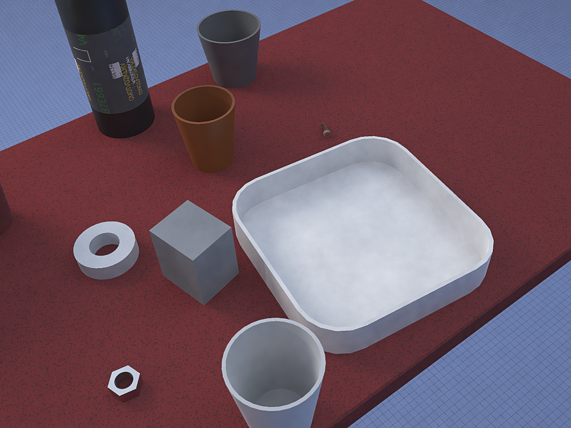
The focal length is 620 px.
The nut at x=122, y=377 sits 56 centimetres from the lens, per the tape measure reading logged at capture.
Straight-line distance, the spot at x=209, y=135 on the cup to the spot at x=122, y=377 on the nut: 27.8 centimetres.
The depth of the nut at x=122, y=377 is 56 centimetres.
